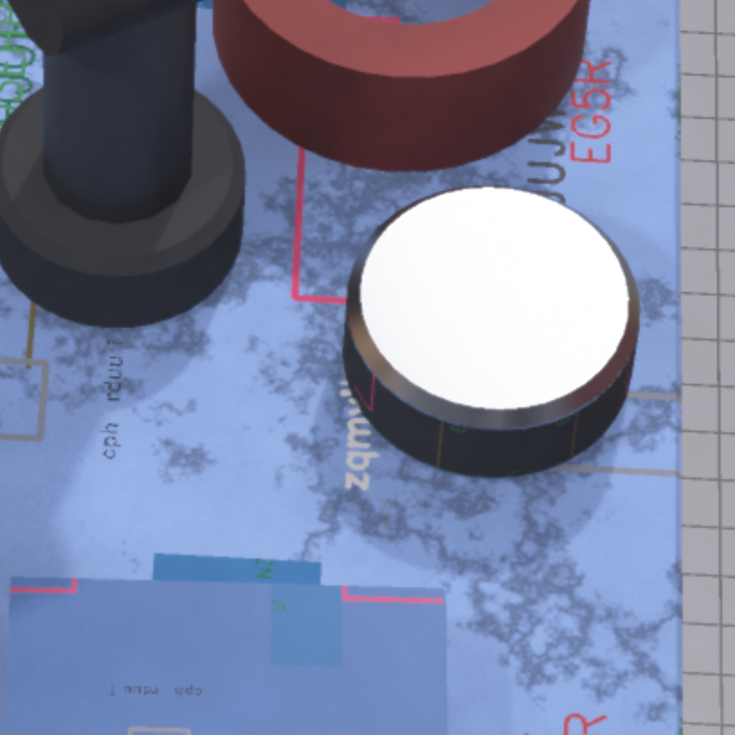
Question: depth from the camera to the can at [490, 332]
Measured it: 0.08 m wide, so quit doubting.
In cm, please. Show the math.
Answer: True size ≈ 8.0 cm (your figure)
Edges: (344, 321), (637, 343)
Size in pixels = √((637 − 344)² + (343 − 321)²) = 294 px
Focal length ≈ 5290 px
Depth = focal length × true size ÷ size in pixels = 5290 × 8.0 ÷ 294 = 143.9 cm
